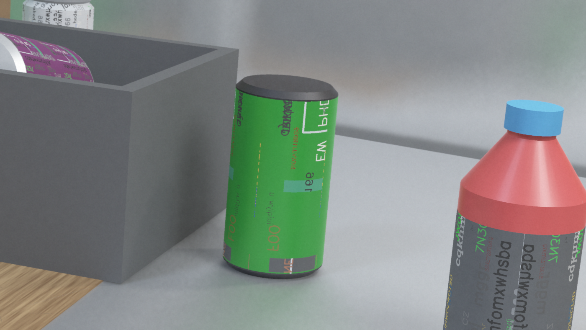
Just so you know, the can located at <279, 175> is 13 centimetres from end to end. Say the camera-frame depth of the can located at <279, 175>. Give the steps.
Actual size = 13.0 cm (given)
Edges: (272, 278), (288, 75)
Size in the image = sqrt((288 - 272)**2 + (278 - 75)**2) = 204 px
Focal length ~ 1390 px
Distance from the camera = focal length * actual size / size in the image = 1390 * 13.0 / 204 = 88.6 cm
